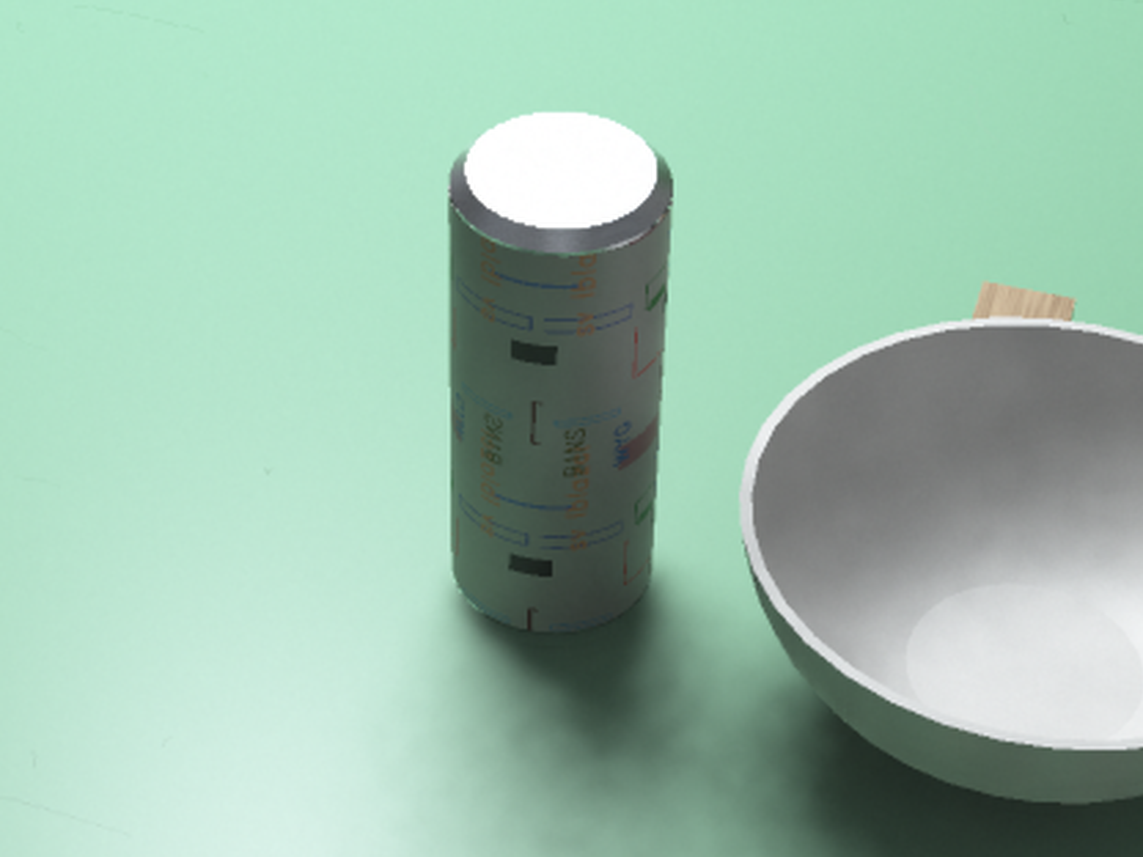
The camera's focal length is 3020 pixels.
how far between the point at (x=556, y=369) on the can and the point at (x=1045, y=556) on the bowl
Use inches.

roughly 6.3 inches

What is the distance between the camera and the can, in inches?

28.3 inches.

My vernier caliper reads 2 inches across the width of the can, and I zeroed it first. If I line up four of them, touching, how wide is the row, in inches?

That comes to 8 inches.

